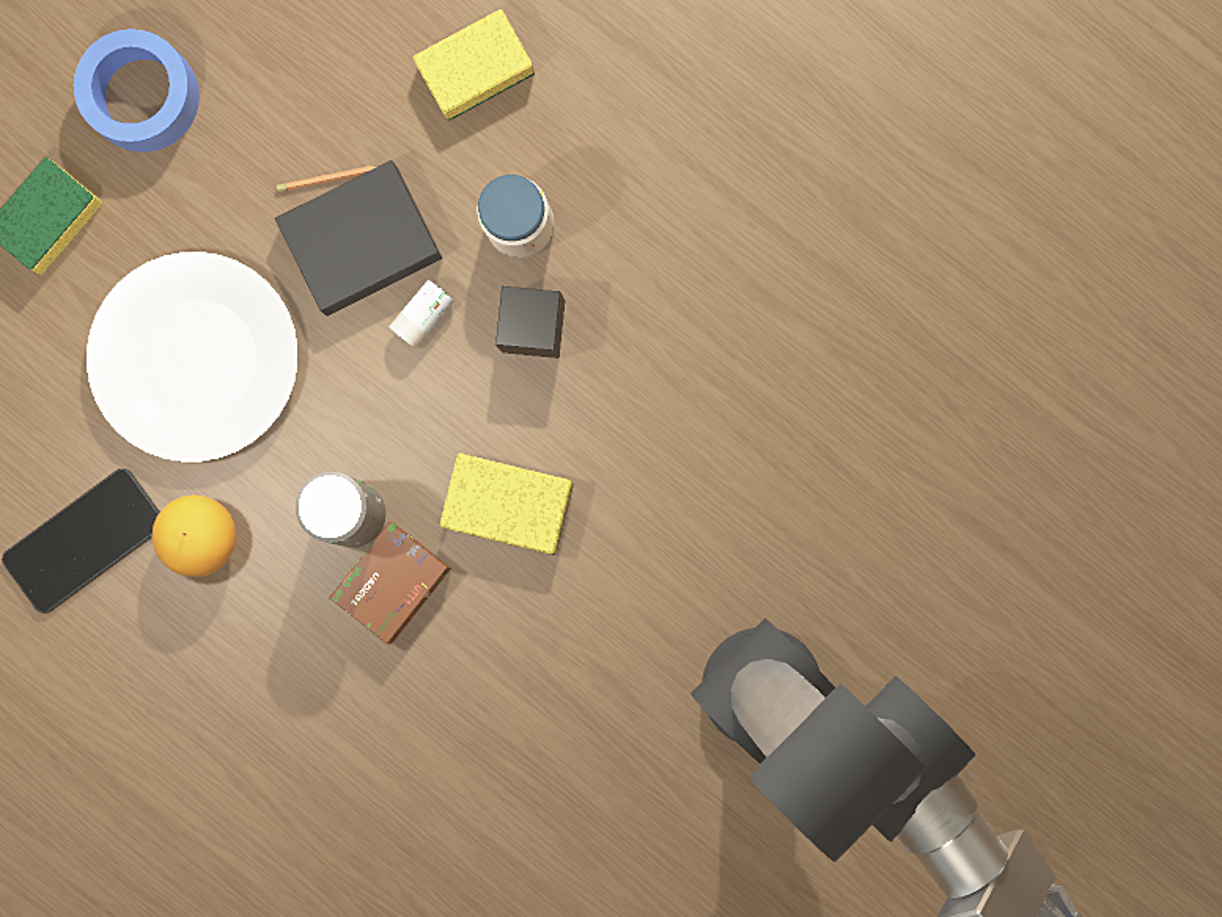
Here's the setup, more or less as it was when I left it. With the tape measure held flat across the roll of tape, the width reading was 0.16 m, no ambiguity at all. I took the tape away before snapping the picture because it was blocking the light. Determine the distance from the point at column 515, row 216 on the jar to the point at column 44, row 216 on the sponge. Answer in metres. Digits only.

0.62

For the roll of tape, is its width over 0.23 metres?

no

